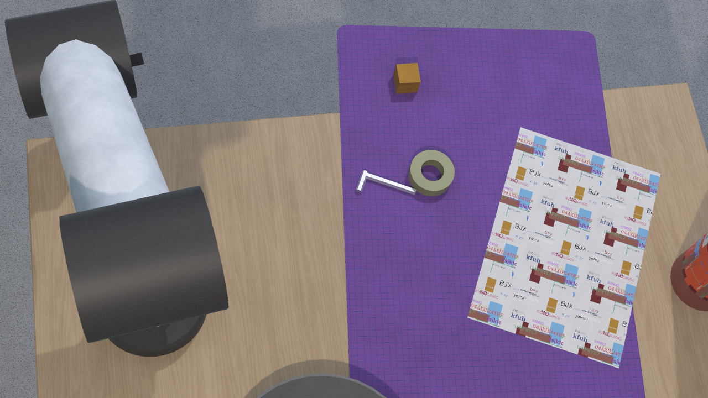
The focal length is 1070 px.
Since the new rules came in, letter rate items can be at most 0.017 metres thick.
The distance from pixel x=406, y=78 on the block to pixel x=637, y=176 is 0.4 metres.
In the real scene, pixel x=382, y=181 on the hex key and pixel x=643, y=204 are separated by 0.4 metres, point to point.
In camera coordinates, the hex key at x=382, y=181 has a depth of 1.5 metres.
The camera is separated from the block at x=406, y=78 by 1.5 metres.
